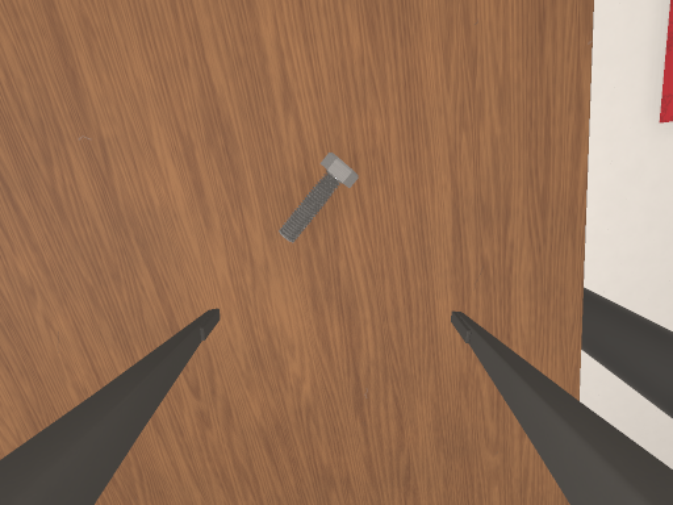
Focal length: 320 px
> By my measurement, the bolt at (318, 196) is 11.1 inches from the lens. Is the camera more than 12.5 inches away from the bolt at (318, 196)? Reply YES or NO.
NO.
